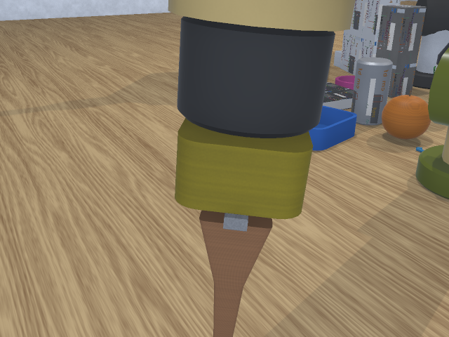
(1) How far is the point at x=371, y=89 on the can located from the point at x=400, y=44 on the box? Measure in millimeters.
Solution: around 249 mm
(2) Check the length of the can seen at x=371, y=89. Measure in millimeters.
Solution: around 128 mm
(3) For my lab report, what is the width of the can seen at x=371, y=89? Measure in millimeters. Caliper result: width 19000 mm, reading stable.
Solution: Roughly 64 mm. The 19000 mm figure must have the wrong number or unit.
